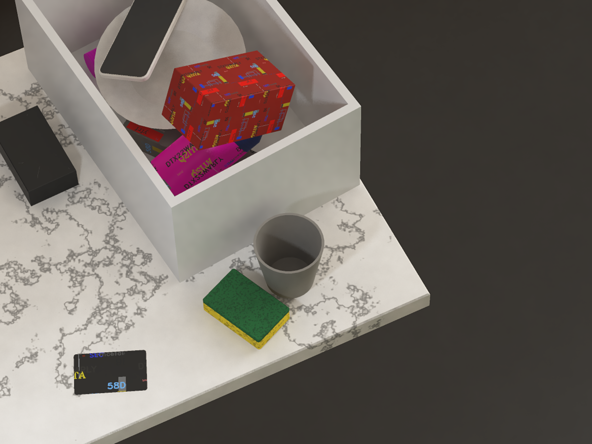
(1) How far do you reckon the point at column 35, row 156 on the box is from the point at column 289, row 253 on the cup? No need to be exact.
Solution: 34 cm.
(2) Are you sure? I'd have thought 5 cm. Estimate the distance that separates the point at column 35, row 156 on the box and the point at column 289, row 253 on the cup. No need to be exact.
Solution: 34 cm.
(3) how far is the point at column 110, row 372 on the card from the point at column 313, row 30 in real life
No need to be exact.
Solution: 147 cm.
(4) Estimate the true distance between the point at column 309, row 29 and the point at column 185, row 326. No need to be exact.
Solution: 141 cm.
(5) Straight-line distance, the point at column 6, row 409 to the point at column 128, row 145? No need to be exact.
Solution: 34 cm.
